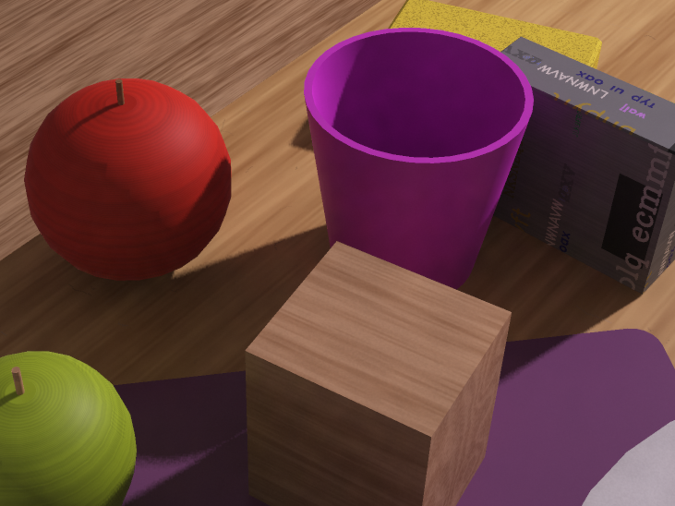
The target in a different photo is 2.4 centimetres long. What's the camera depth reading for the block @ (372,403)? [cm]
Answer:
about 35.1 centimetres
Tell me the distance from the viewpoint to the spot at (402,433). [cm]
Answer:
about 34.9 centimetres
